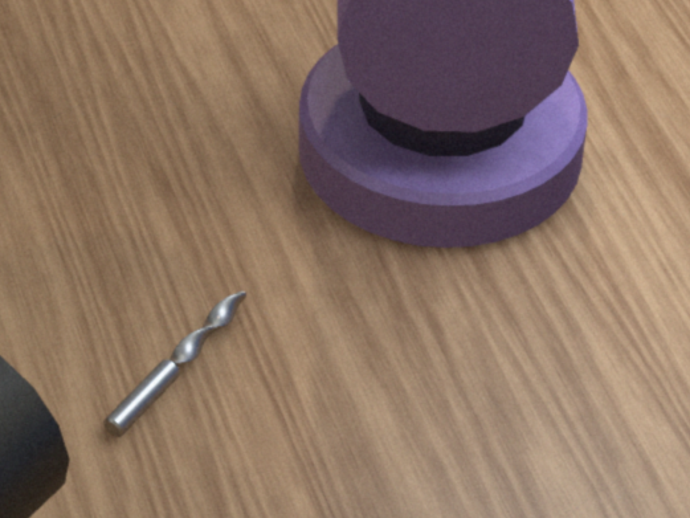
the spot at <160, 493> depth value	99 cm
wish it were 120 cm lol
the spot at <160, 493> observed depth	99 cm
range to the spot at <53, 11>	122 cm
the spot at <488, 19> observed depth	101 cm
